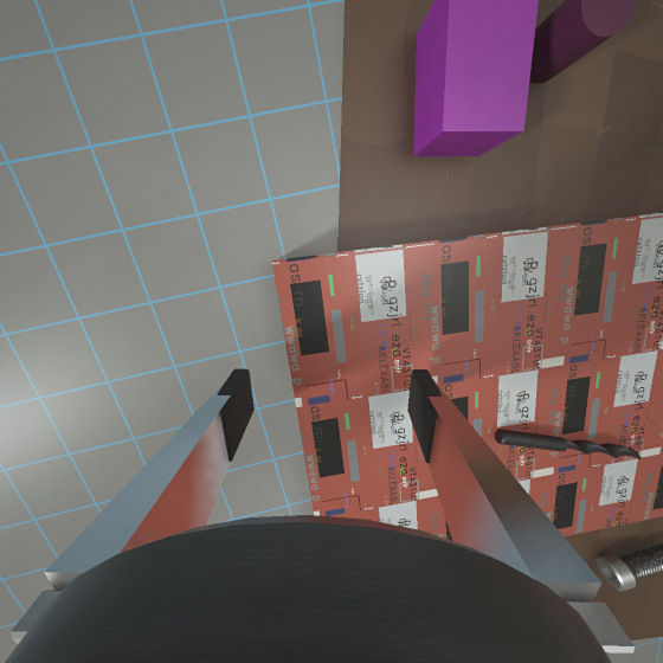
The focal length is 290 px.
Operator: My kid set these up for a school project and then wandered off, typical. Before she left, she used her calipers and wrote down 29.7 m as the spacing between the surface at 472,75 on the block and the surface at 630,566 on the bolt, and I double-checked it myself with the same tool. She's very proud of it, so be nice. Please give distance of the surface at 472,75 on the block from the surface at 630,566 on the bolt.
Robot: It looks closer to 29.7 centimetres, so I'd double-check that 29.7 m.
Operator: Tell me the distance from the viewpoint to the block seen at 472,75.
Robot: 9.8 centimetres
